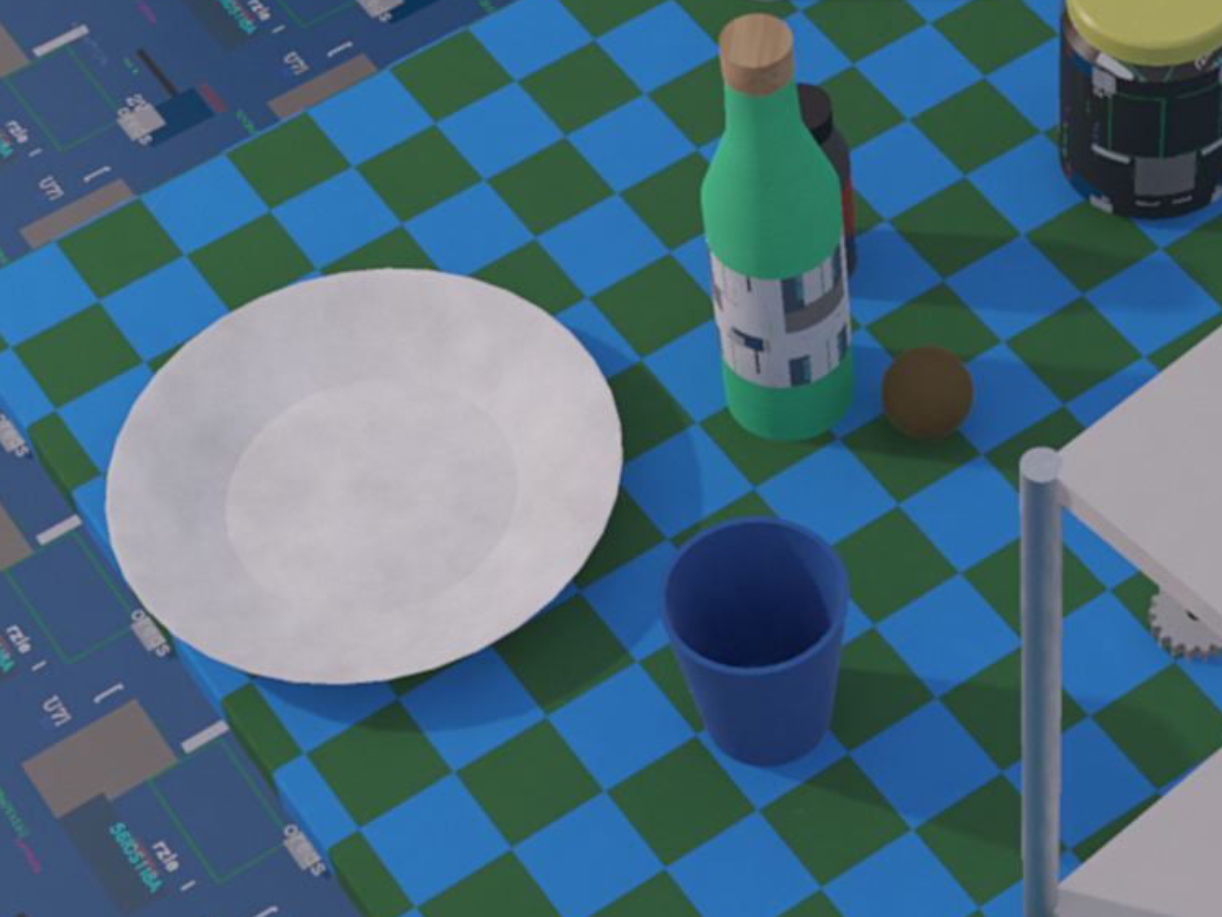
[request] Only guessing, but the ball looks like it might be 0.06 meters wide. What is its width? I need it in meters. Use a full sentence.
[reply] For the ball, the width is 0.04 meters.
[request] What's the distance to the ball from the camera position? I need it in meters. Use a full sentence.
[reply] The ball is at a depth of 1.47 meters.
